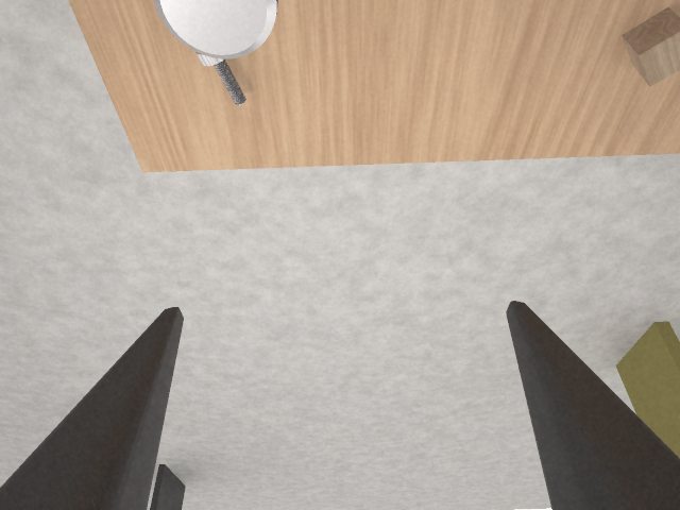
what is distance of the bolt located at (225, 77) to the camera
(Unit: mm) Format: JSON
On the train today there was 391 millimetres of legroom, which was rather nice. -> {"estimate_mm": 360}
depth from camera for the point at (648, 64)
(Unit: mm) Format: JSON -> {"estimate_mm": 344}
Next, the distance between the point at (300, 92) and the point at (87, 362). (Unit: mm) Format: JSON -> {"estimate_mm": 1930}
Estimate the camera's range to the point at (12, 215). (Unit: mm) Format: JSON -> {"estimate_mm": 1315}
